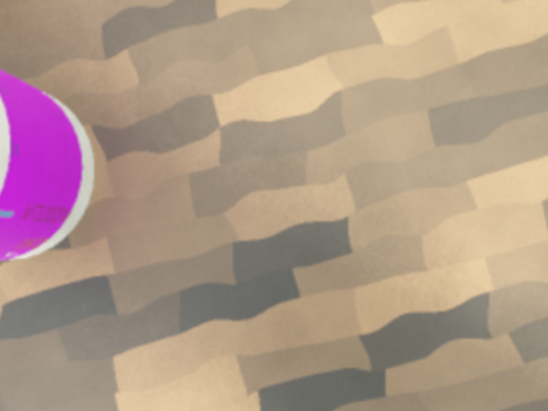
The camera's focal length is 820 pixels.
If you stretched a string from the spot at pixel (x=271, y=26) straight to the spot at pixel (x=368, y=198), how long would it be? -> Around 7.5cm.
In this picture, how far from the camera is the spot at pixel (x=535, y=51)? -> Around 30.1cm.
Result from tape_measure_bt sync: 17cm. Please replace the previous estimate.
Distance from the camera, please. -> 17cm.
